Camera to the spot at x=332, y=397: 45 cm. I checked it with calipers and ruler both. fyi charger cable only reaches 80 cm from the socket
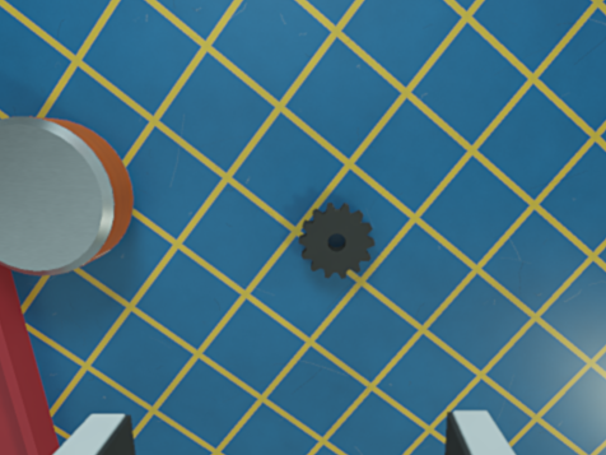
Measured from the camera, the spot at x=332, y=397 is 45 cm away.
